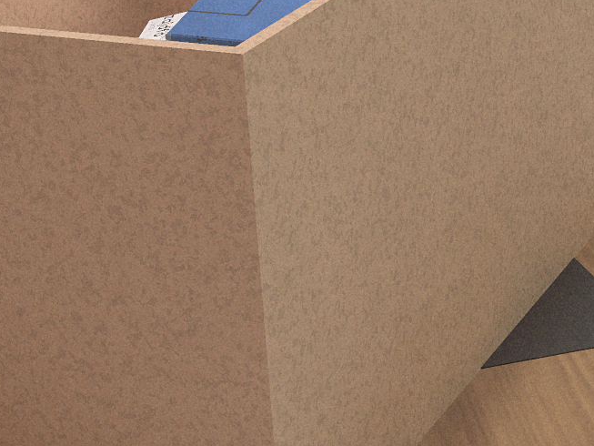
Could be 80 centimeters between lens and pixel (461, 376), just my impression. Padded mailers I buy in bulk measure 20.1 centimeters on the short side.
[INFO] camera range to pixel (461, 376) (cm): 82.9
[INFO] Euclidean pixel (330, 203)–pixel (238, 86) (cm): 8.7
